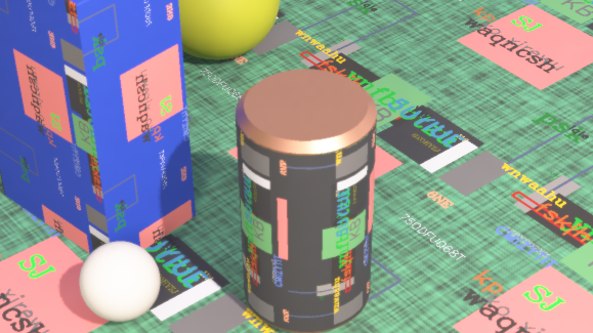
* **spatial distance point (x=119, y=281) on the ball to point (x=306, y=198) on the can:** 11 cm
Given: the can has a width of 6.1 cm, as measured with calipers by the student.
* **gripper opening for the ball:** 3.8 cm
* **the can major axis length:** 12.6 cm
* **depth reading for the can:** 56.1 cm
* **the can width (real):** 6.1 cm
